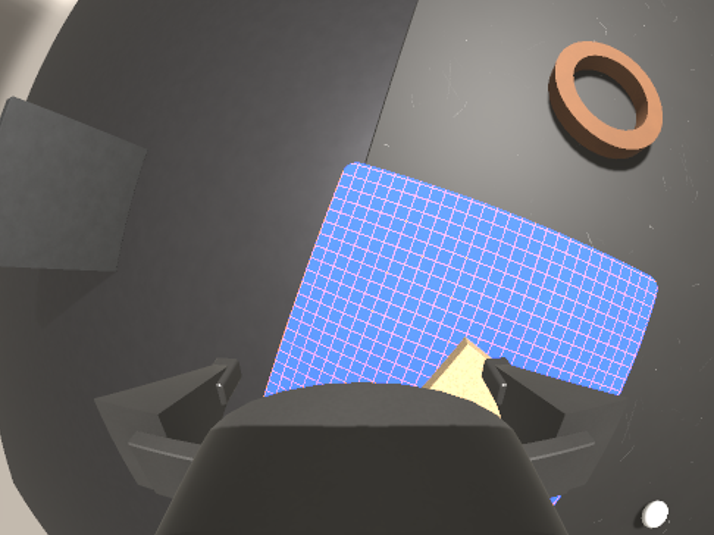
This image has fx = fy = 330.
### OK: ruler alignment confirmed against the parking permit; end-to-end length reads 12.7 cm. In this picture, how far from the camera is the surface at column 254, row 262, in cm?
about 101.9 centimetres

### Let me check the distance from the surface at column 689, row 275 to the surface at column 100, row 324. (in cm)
about 189.2 centimetres

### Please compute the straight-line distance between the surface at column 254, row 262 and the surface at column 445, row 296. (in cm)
about 87 centimetres

